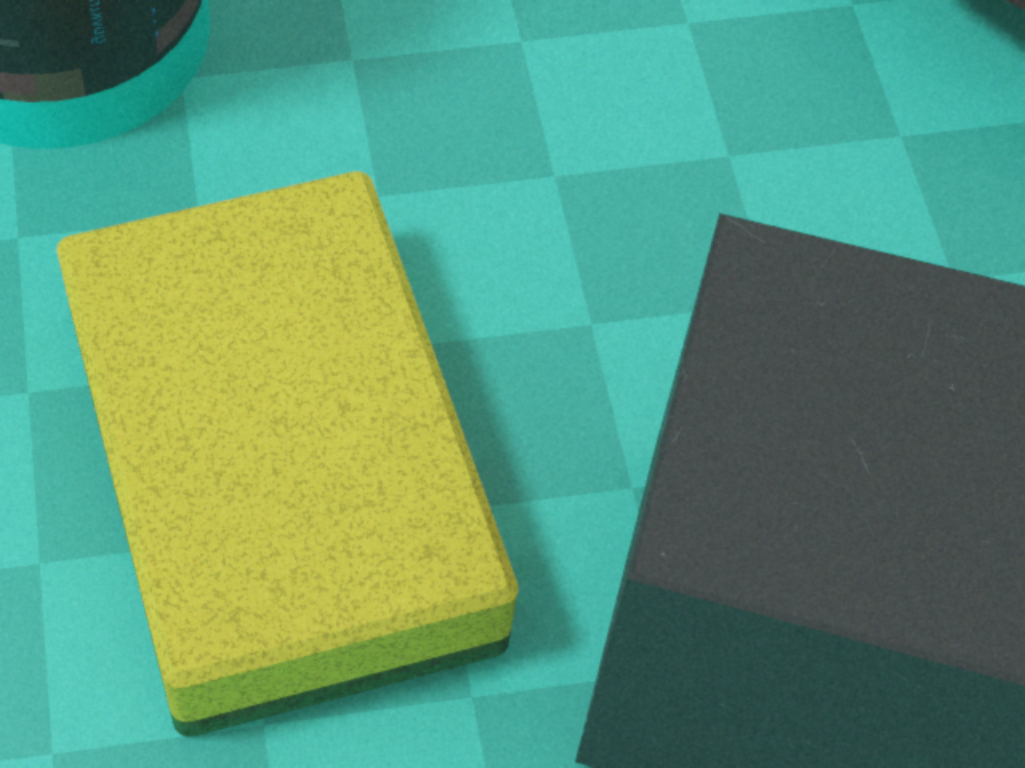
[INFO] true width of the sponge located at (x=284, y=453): 6 cm
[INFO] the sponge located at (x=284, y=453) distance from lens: 33.1 cm
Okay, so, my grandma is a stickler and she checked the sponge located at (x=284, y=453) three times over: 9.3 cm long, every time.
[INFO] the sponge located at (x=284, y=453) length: 9.3 cm
